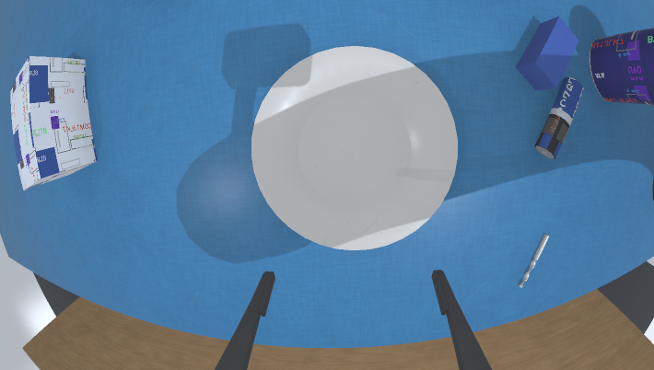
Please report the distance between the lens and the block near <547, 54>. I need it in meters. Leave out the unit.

0.119

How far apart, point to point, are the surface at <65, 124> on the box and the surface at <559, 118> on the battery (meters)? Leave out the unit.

0.447

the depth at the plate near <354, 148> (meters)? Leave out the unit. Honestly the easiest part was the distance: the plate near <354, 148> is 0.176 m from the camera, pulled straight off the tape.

0.176

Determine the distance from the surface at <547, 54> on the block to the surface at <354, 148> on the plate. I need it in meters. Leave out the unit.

0.164

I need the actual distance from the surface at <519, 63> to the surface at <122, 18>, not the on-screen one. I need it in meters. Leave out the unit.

0.363

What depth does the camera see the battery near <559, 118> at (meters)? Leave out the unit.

0.138

